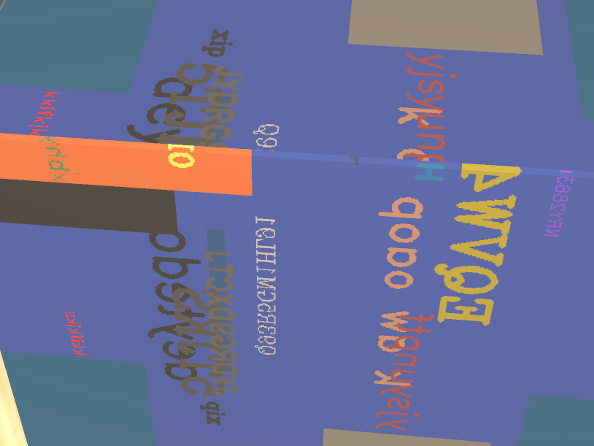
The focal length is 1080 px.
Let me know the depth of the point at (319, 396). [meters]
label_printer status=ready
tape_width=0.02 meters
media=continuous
About 0.24 meters
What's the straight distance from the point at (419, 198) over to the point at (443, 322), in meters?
About 0.03 meters
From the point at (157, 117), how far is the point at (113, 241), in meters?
About 0.03 meters
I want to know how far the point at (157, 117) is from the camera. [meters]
About 0.2 meters
